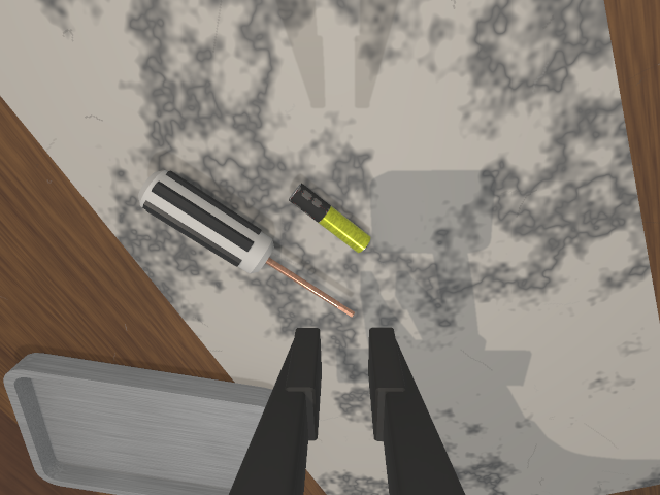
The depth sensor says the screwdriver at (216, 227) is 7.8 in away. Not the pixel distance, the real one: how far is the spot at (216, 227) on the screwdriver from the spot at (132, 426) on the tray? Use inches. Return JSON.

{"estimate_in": 8.6}

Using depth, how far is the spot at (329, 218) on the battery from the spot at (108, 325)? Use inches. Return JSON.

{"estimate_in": 7.2}

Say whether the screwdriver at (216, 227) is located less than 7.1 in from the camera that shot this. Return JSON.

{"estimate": false}

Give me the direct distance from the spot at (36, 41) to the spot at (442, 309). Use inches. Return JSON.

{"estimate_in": 10.5}

